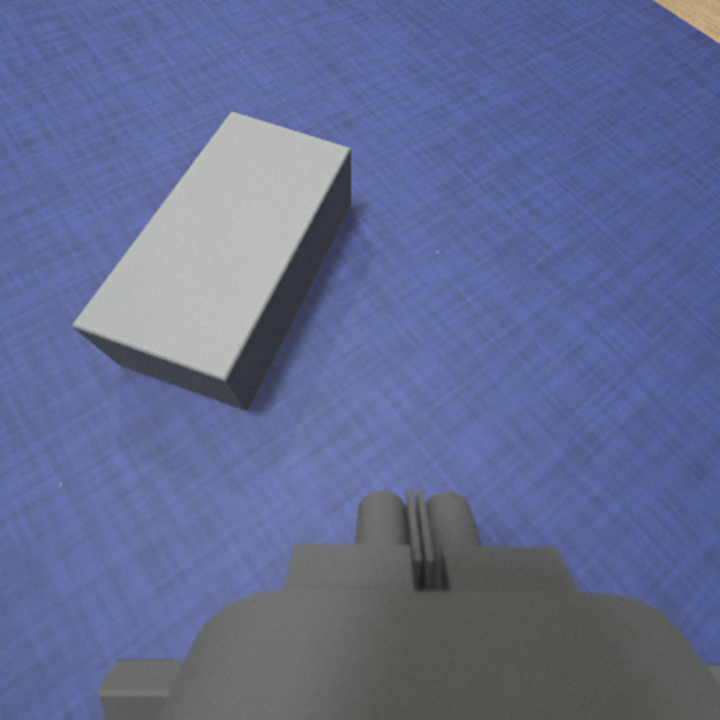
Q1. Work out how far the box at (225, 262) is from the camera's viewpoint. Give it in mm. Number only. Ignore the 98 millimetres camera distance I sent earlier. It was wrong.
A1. 181

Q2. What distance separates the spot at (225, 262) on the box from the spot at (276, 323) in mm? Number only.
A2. 32

